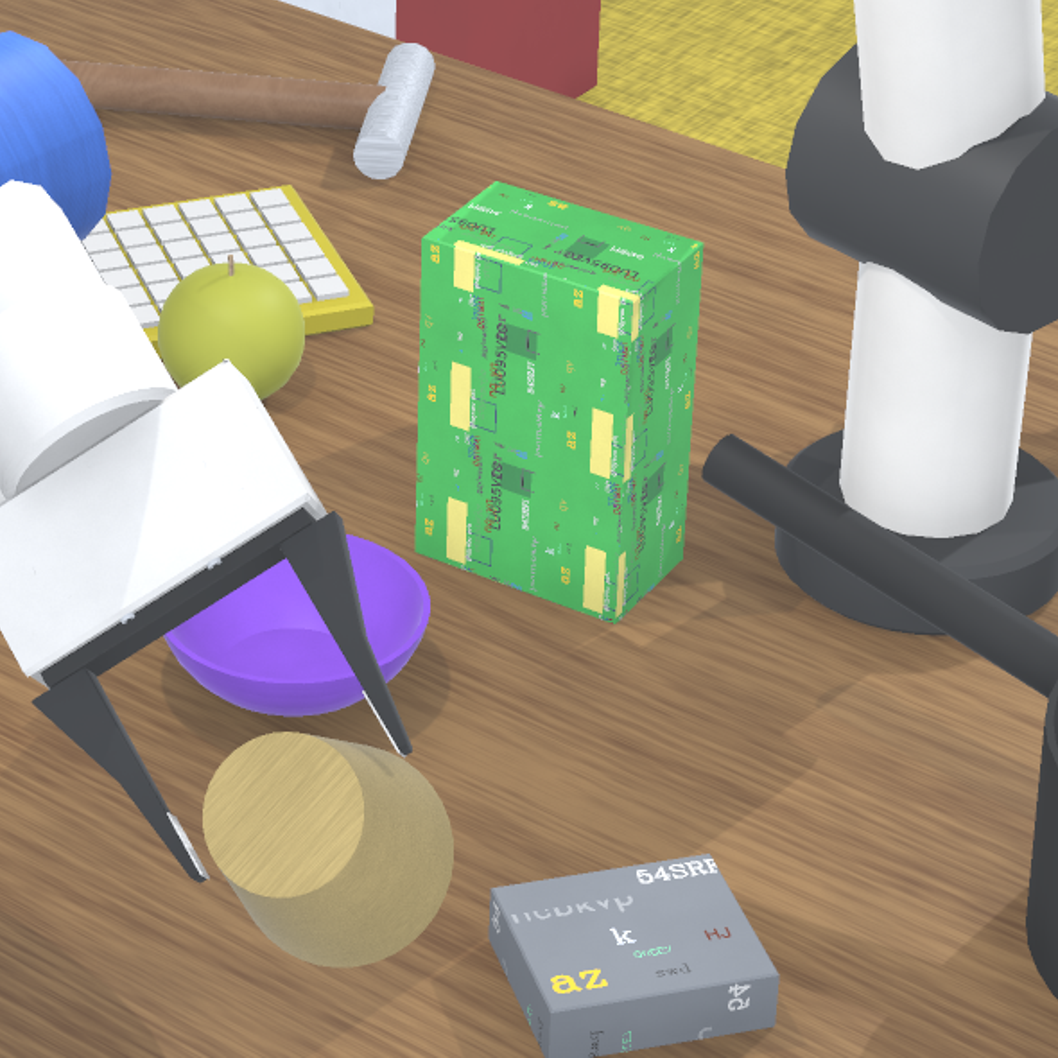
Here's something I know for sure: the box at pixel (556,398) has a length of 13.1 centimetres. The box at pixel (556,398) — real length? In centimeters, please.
13.1 cm
